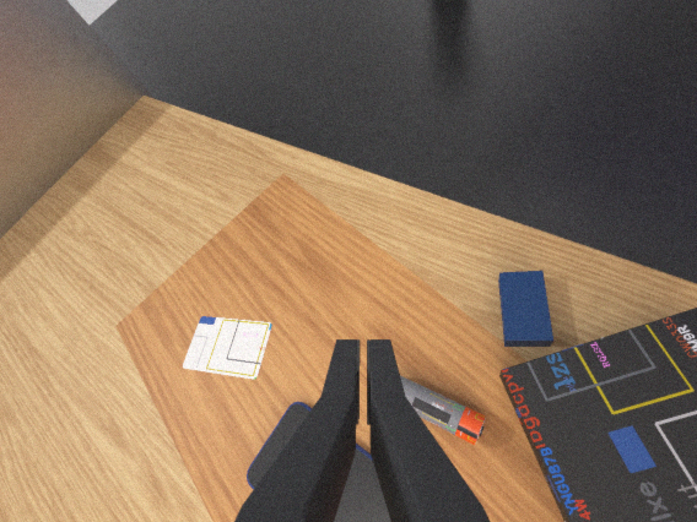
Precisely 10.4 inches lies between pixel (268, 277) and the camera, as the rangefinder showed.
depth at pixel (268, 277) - 10.4 inches
